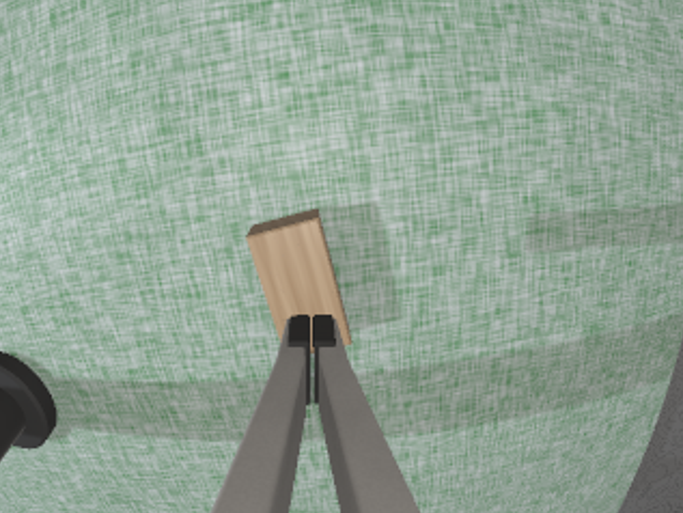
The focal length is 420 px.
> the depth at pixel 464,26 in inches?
8.4
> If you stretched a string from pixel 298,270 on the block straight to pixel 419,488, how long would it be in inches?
9.1
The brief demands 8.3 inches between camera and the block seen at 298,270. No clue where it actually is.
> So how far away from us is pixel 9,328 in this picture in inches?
9.7
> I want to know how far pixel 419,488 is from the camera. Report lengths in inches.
12.5
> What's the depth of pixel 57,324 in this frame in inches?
9.8
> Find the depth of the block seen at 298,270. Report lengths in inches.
8.7
